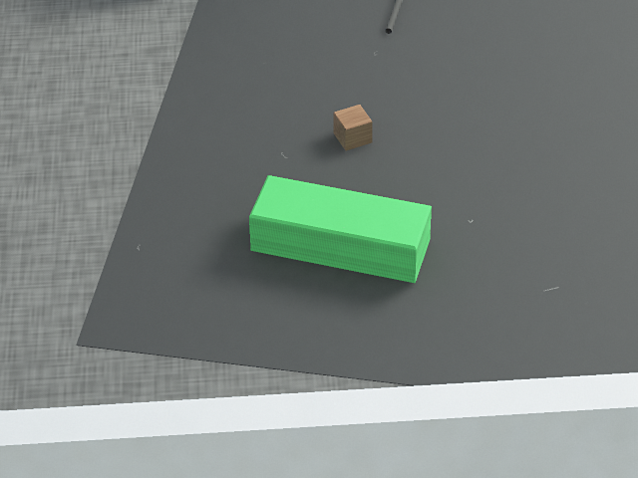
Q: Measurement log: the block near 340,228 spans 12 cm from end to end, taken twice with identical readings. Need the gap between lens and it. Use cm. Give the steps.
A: Physical size = 12.0 cm (from the question)
Opposite edges: (251, 211), (426, 245)
Apparent size = √((426 − 251)² + (245 − 211)²) = 178 px
Focal length ≈ 1700 px
Distance from the camera = focal length × physical size ÷ apparent size = 1700 × 12.0 ÷ 178 = 114.6 cm
